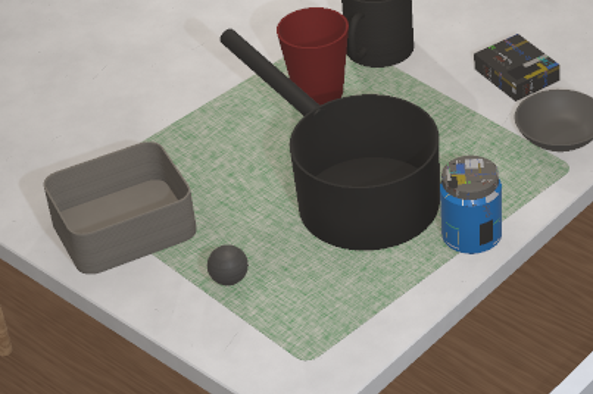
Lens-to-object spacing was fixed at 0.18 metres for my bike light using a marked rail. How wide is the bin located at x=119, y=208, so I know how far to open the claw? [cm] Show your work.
Distance from the camera ≈ 194.9 cm
Edges: (54, 230), (186, 184)
Span in pixels = √((186 − 54)² + (230 − 184)²) = 140 px
Focal length ≈ 1710 px
Physical span = distance from the camera × span in pixels / focal length = 194.9 × 140 / 1710 = 16.0 cm
